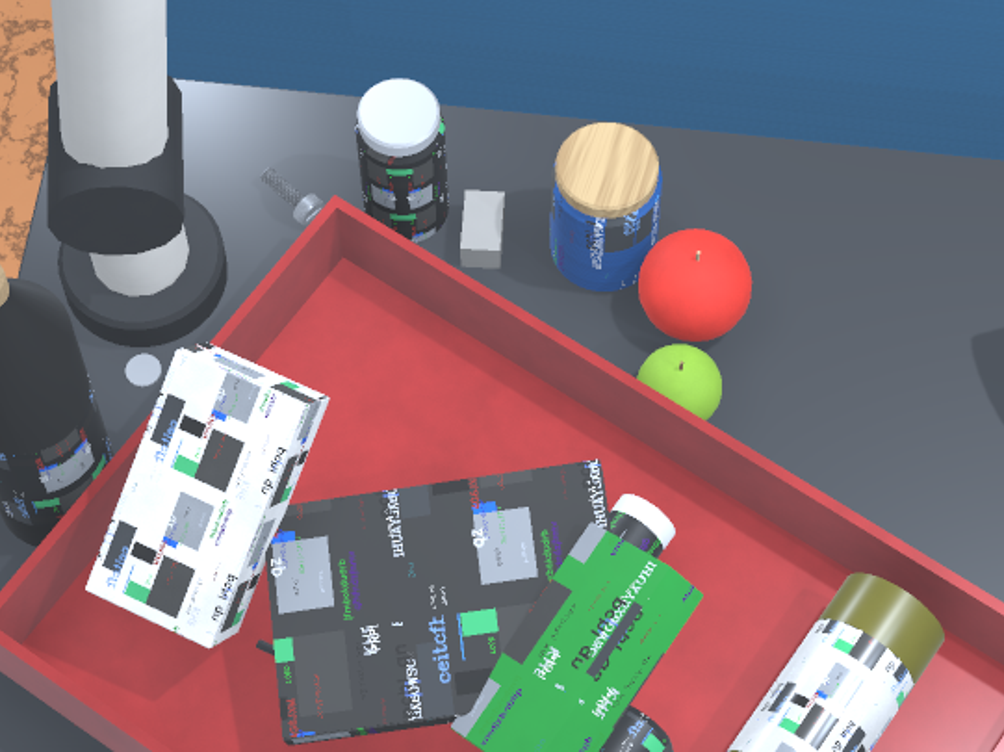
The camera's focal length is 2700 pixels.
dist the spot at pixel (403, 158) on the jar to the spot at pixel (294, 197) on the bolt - 0.14 metres
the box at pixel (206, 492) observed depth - 1.76 metres
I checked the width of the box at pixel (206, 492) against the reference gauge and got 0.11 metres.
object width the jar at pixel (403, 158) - 0.07 metres
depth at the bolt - 2.1 metres
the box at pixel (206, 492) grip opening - 0.11 metres
